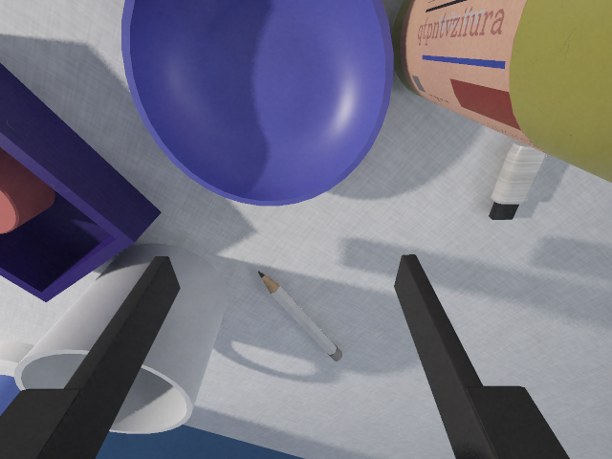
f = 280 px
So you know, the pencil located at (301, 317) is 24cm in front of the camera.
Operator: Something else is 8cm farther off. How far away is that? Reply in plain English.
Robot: It works out to 32cm.
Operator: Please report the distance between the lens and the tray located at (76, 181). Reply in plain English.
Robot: 15.2cm.
